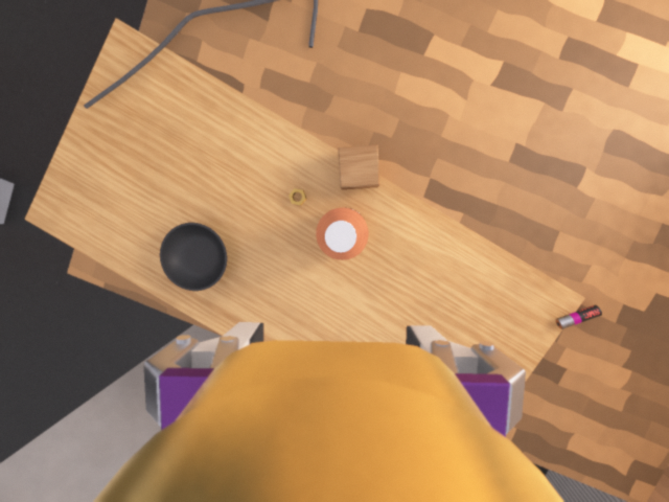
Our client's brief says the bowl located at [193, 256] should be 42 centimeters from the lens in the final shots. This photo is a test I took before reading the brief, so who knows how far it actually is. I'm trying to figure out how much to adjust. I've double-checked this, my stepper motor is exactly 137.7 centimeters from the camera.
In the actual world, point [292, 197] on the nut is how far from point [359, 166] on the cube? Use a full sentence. Between point [292, 197] on the nut and point [359, 166] on the cube, the distance is 9.6 centimeters.
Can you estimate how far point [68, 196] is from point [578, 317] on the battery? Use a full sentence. In the real scene, point [578, 317] on the battery and point [68, 196] are separated by 67.7 centimeters, point to point.
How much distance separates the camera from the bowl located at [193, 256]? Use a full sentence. Seen from the camera, the bowl located at [193, 256] lies at a depth of 47.1 centimeters.
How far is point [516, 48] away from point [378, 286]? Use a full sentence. Going straight from point [516, 48] to point [378, 286] covers 32.9 centimeters.
